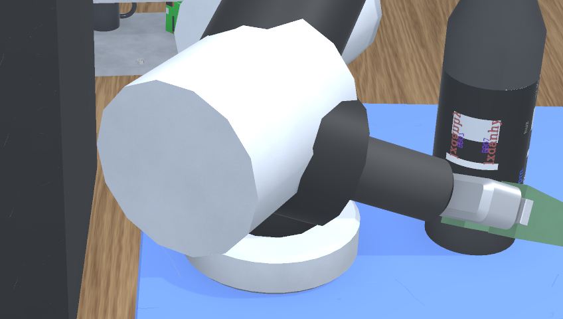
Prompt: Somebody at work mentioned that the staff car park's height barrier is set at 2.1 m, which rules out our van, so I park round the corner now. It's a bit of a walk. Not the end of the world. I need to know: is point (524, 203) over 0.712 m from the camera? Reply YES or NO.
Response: YES

